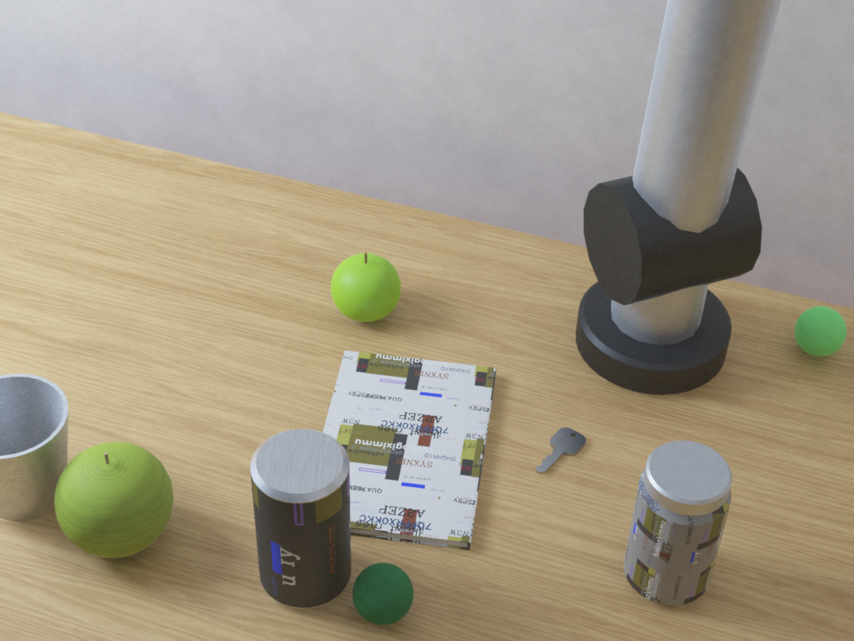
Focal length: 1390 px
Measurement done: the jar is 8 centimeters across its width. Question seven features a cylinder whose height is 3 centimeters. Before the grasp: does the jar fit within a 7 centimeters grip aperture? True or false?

False.

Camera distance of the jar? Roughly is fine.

121 centimeters.

